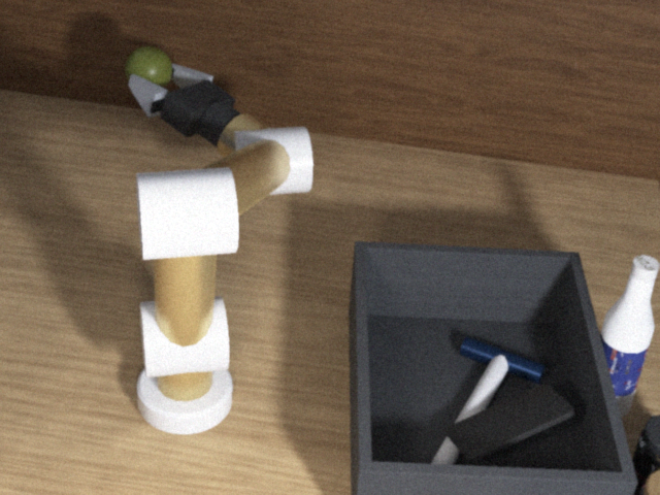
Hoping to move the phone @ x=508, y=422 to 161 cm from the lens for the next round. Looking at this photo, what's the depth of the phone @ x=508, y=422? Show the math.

Actual size ~ 14.5 cm
Edge pixels: (456, 446), (562, 398)
Size in pixels = sqrt((562 - 456)**2 + (446 - 398)**2) = 116 px
Focal length ~ 1210 px
Distance from the camera = focal length * actual size / size in pixels = 1210 * 14.5 / 116 = 151.2 cm
